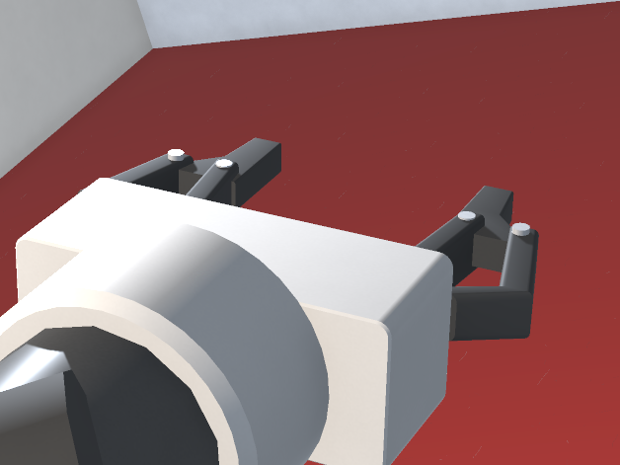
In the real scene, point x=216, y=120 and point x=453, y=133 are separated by 53 cm, point to point.
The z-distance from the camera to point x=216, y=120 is 365 cm.
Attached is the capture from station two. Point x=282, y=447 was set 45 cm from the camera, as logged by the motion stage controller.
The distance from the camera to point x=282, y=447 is 45 cm.
